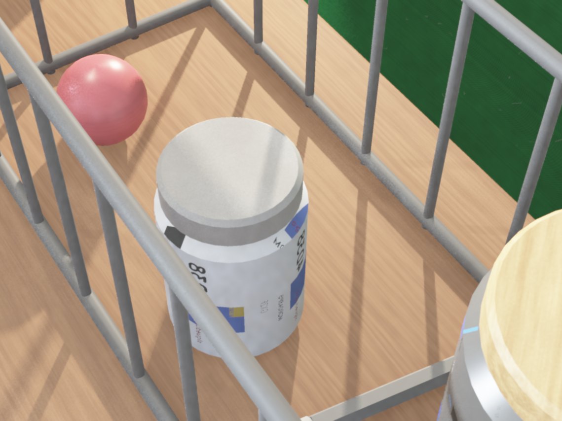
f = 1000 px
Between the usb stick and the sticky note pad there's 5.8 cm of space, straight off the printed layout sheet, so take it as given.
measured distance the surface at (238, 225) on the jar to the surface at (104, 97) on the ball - 14.8 cm
